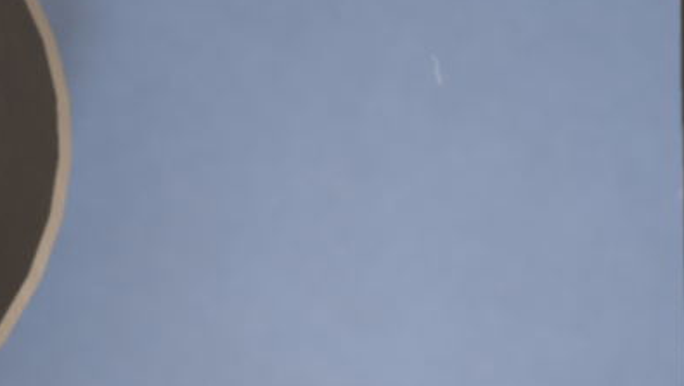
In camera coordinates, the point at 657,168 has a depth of 38.3 centimetres.
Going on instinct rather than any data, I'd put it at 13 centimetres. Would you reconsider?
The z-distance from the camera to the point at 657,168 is 38.3 centimetres.
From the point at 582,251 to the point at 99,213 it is 17.8 centimetres.
